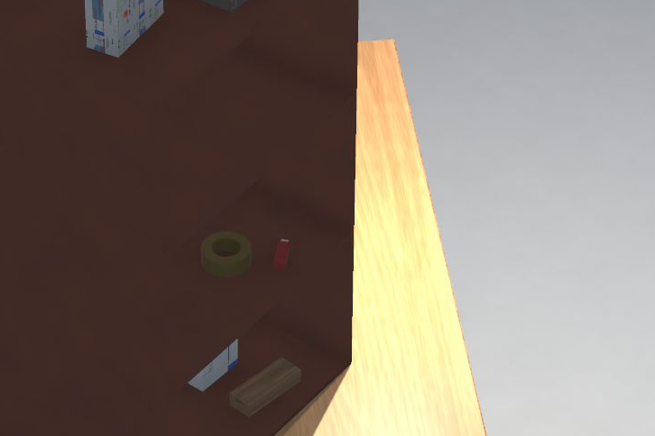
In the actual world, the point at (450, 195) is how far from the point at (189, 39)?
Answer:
180 centimeters
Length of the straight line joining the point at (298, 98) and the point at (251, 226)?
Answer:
20 centimeters
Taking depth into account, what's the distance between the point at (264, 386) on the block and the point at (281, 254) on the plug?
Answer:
18 centimeters
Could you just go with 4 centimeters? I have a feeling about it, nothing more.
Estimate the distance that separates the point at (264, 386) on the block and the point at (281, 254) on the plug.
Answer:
18 centimeters
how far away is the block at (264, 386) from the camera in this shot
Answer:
357 centimeters
